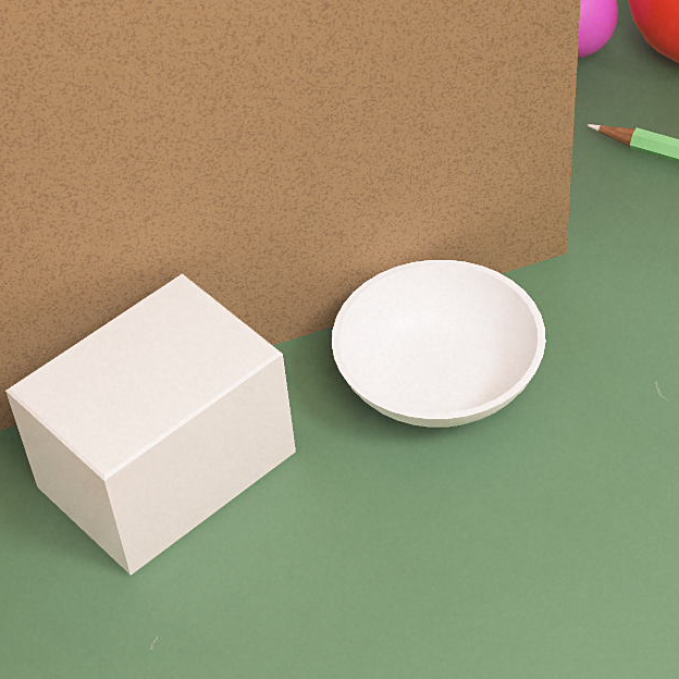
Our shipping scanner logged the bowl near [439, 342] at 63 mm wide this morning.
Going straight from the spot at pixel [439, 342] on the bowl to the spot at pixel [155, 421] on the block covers 108 mm.
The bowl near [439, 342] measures 63 mm across.
